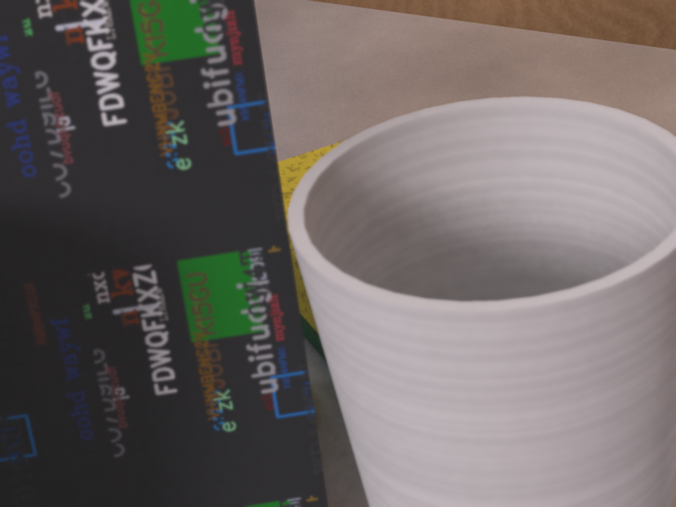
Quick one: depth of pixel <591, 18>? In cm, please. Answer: 85.6
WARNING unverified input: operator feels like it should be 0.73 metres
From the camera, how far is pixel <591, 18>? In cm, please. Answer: 85.6
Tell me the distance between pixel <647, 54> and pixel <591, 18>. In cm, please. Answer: 20.4
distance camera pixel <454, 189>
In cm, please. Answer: 43.5
